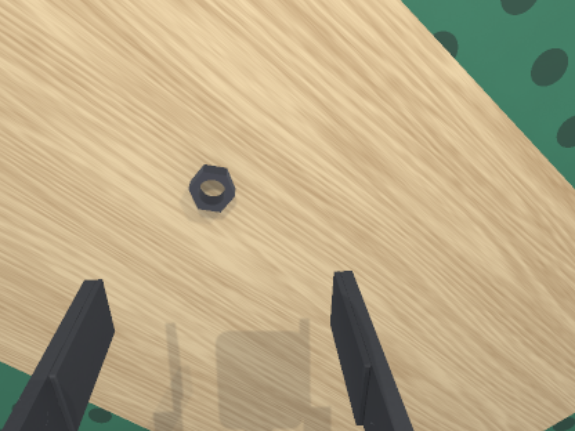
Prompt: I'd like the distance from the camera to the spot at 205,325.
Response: About 25.7 cm.

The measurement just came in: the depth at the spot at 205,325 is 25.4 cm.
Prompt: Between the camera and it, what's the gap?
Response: 25.4 cm.

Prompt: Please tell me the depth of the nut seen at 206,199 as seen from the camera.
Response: About 21.2 cm.

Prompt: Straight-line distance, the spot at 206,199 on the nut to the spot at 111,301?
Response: About 8.7 cm.

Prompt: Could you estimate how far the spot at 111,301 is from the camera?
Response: About 24 cm.

